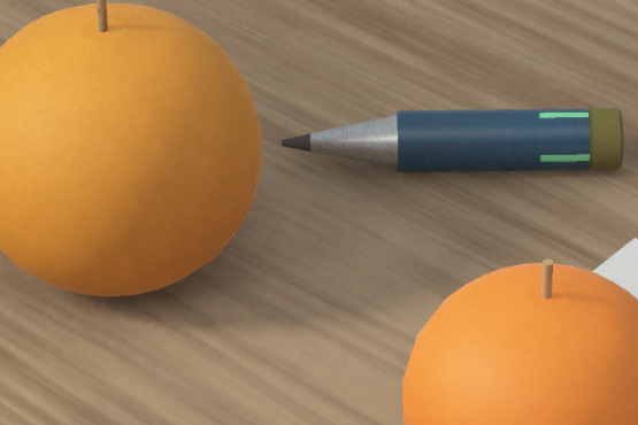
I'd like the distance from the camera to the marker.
841 mm
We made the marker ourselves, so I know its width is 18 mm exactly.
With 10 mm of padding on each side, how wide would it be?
38 mm
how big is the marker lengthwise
103 mm
